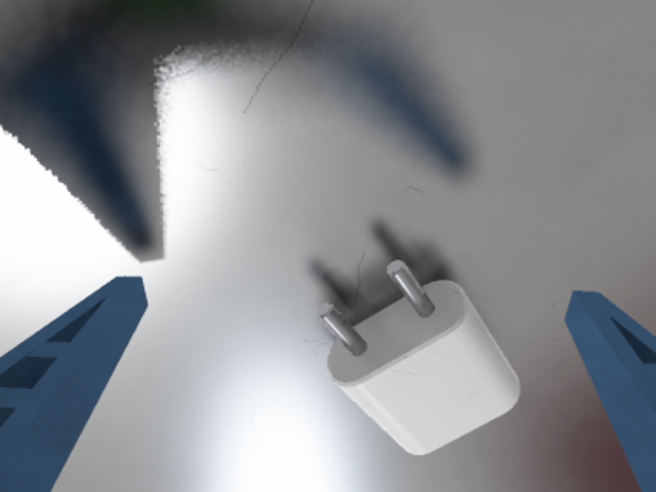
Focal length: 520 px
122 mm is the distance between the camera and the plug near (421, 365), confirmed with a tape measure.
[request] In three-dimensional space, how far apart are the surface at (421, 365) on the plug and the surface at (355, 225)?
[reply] about 37 mm
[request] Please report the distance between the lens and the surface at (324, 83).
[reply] about 97 mm
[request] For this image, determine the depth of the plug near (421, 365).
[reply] 122 mm
